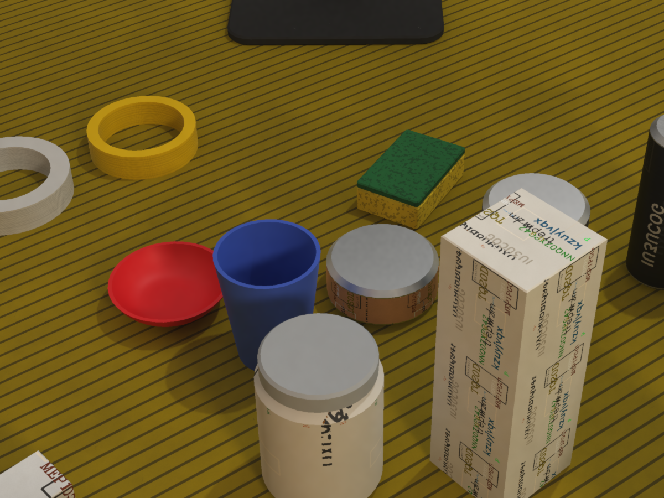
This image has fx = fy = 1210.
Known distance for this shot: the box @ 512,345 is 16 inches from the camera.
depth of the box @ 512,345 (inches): 16
